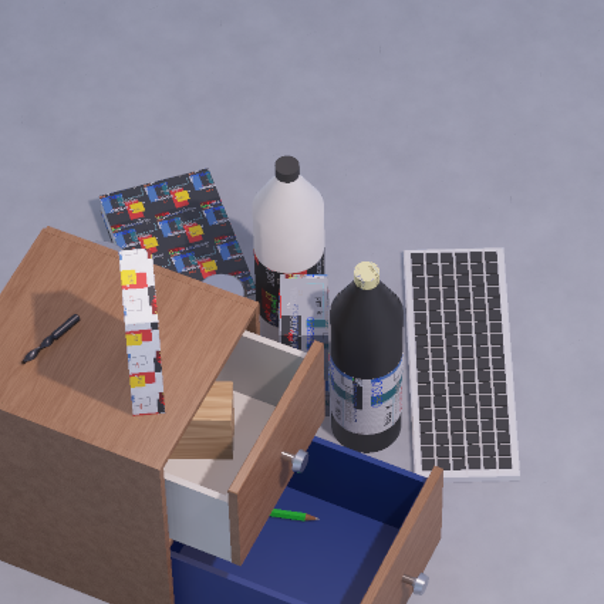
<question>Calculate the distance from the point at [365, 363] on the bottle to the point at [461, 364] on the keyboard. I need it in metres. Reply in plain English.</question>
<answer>The distance from the point at [365, 363] on the bottle to the point at [461, 364] on the keyboard is 0.25 m.</answer>
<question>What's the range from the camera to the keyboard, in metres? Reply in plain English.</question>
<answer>The z-distance from the camera to the keyboard is 4.33 m.</answer>
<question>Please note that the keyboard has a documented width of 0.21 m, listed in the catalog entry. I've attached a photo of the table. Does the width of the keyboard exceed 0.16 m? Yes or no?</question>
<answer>Yes</answer>
